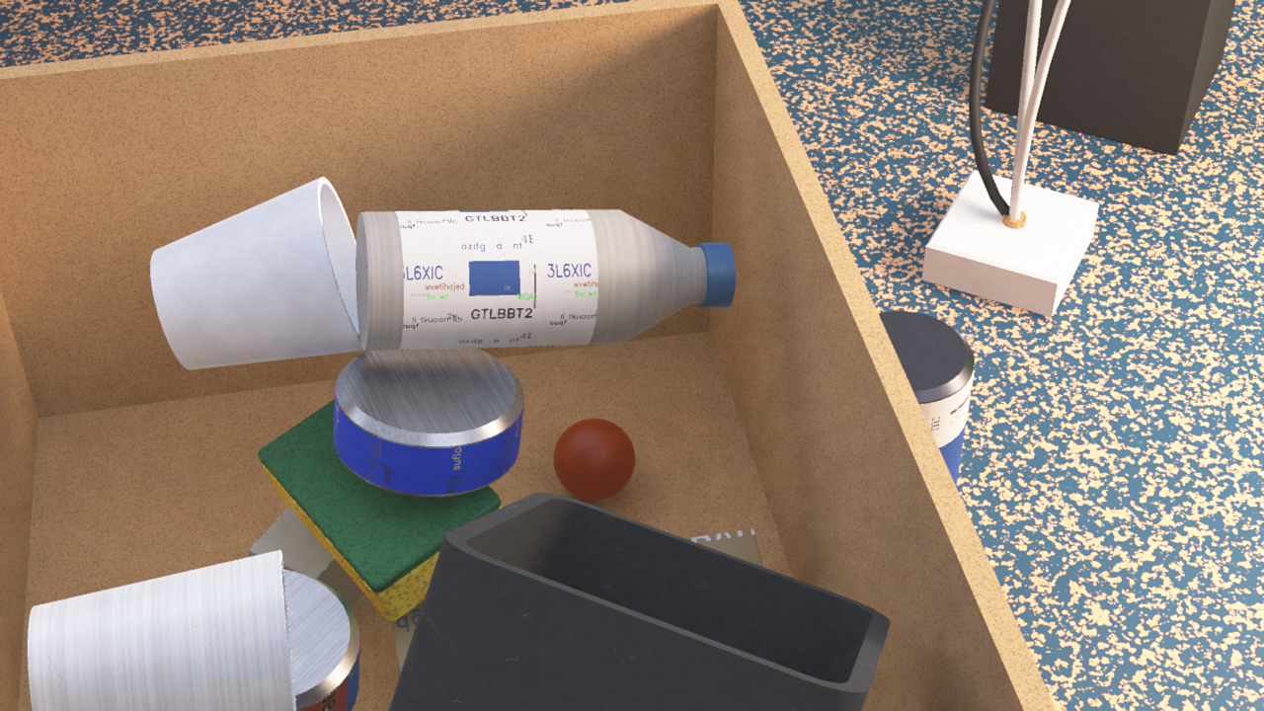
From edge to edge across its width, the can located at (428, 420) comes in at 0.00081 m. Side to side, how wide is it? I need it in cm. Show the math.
0.00081 m can't be right, so I'll go by the picture.
Distance ≈ 83.7 cm
Edges: (334, 423), (521, 423)
Span in the image = 521 - 334 = 187 px
Focal length ≈ 1890 px
Physical span = distance · span in the image / focal length = 83.7 · 187 / 1890 = 8.3 cm
